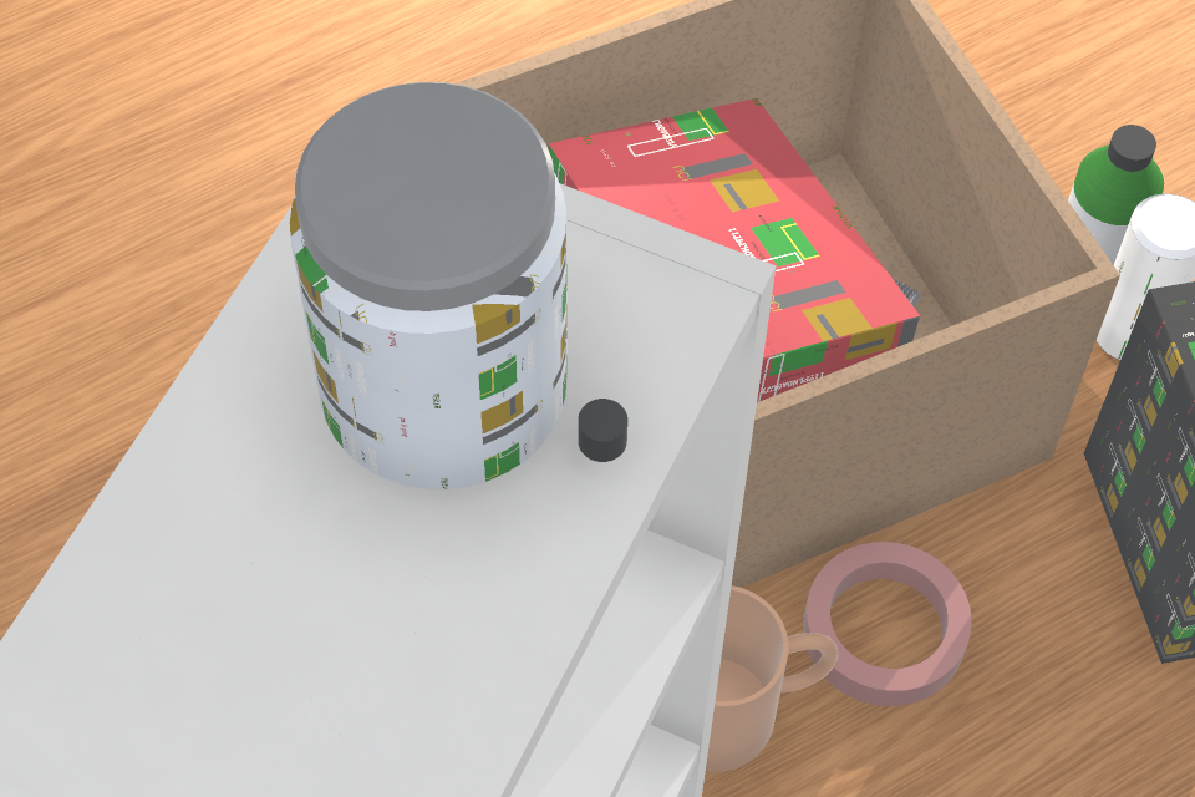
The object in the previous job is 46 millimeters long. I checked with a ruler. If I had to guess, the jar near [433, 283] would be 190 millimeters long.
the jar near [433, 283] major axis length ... 140 millimeters
